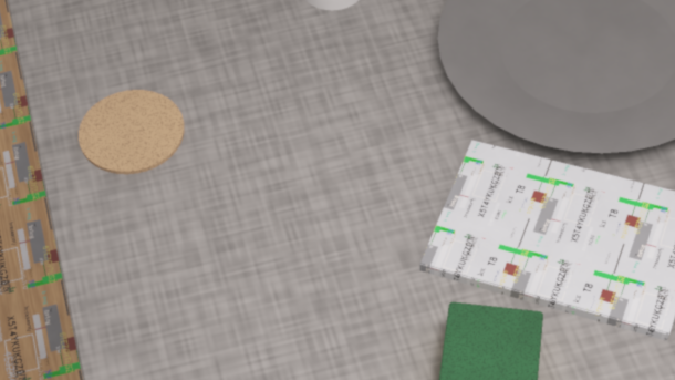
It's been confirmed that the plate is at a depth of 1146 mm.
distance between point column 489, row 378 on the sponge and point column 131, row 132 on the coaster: 404 mm
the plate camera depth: 1146 mm
